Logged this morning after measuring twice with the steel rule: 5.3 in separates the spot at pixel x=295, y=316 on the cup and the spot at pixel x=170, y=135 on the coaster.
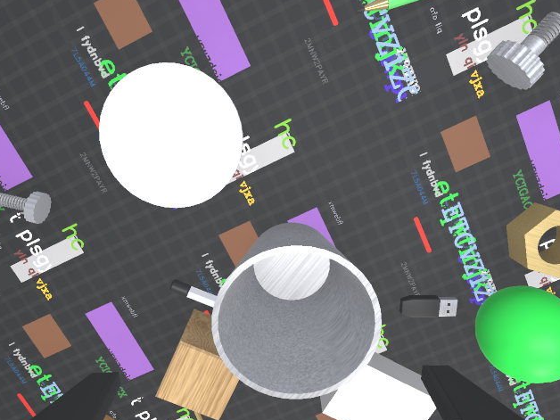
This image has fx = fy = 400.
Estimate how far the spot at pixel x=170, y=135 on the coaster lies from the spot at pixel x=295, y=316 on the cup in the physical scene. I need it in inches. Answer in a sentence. From the spot at pixel x=295, y=316 on the cup to the spot at pixel x=170, y=135 on the coaster it is 5.3 in.
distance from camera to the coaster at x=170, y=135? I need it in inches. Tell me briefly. The camera depth at the coaster at x=170, y=135 is 9.5 in.
